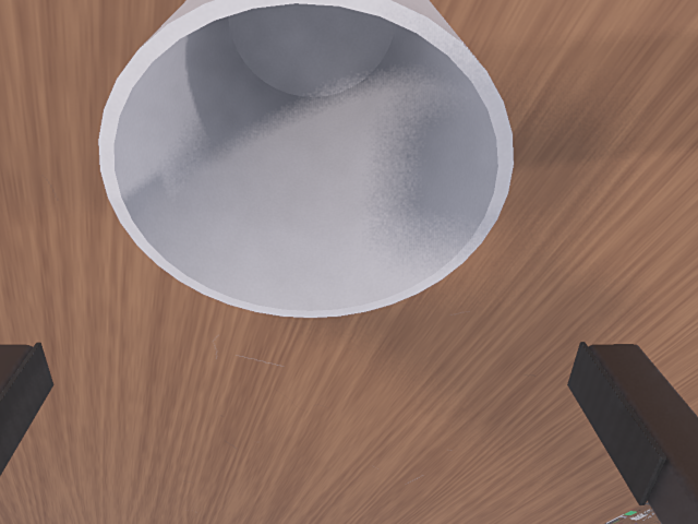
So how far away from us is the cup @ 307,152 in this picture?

7.2 in

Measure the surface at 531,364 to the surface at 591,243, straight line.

4 in

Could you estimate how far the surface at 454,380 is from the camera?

13.9 in

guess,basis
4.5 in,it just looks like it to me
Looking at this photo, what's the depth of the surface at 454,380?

13.9 in

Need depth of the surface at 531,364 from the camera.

13.4 in

